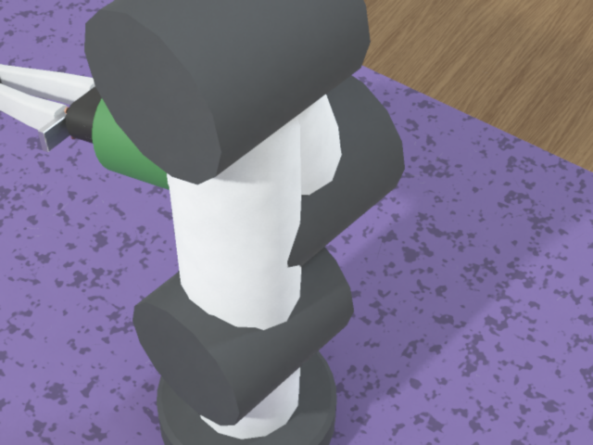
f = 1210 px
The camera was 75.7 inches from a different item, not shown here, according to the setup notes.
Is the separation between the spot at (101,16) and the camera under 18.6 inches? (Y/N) N
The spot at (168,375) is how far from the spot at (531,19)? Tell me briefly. They're about 59.4 inches apart.
